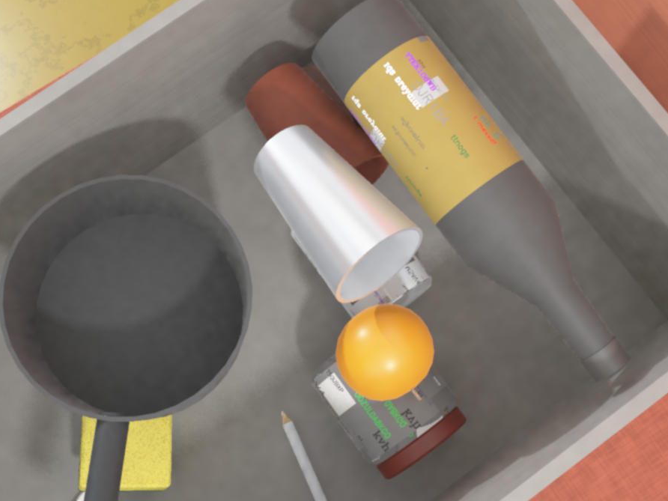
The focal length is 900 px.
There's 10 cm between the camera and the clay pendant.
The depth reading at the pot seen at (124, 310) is 69.8 cm.
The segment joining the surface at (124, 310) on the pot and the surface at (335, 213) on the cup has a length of 20.8 cm.
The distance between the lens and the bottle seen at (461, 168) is 59.7 cm.
